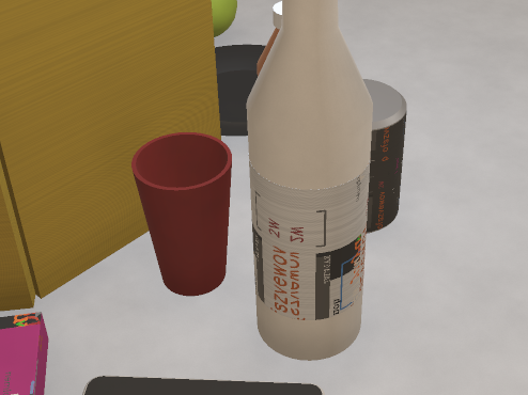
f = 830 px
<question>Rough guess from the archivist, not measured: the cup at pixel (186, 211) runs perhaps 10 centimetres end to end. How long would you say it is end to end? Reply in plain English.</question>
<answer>Approximately 12.2 centimetres.</answer>
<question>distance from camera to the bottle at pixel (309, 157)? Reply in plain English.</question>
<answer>47.4 centimetres or so.</answer>
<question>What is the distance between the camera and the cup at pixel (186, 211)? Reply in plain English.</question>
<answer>About 56.7 centimetres.</answer>
